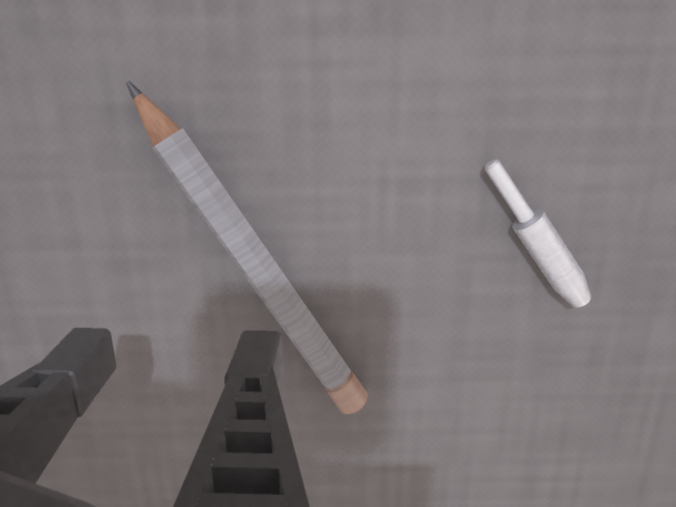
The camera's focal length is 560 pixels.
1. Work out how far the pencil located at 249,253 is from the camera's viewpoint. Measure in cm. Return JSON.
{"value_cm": 13.9}
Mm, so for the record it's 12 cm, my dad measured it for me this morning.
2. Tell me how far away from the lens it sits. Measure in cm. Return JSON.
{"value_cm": 12}
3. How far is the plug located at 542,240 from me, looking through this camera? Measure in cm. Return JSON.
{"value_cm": 12}
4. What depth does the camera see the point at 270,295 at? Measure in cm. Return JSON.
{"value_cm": 12.4}
